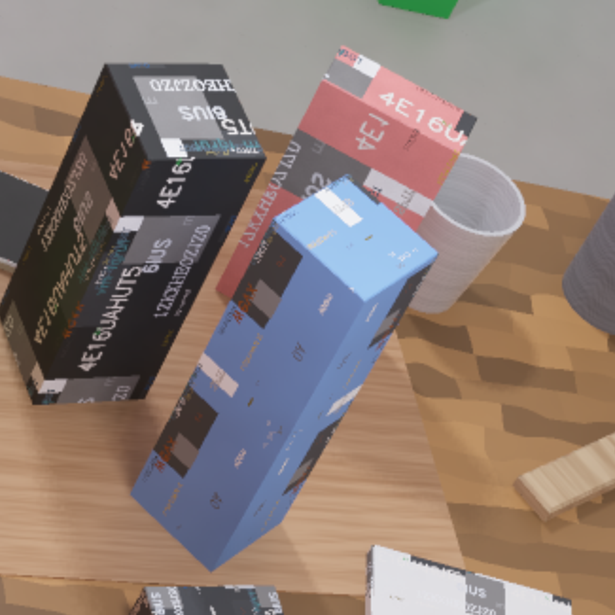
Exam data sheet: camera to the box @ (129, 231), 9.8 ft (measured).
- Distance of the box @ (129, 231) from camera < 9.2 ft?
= No
